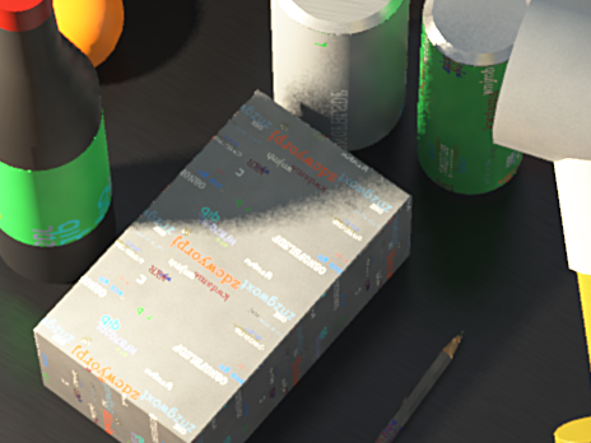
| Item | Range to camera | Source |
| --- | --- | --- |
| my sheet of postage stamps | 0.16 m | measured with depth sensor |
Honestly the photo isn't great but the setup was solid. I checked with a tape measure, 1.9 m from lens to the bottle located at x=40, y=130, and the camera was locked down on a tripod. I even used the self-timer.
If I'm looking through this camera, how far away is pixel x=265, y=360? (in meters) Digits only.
2

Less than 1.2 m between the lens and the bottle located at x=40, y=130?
No

